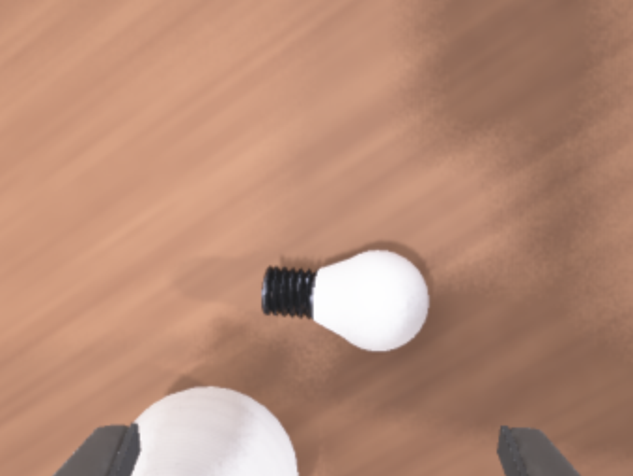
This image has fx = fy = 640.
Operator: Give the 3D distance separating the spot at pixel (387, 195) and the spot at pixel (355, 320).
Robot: ~3.4 cm
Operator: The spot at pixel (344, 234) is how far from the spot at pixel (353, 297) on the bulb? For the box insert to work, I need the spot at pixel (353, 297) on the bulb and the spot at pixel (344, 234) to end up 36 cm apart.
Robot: ~2.4 cm
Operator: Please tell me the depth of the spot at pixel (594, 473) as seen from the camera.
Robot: ~15.5 cm
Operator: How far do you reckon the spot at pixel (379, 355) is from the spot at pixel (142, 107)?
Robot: ~8.5 cm
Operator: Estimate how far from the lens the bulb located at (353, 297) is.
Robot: ~13.6 cm
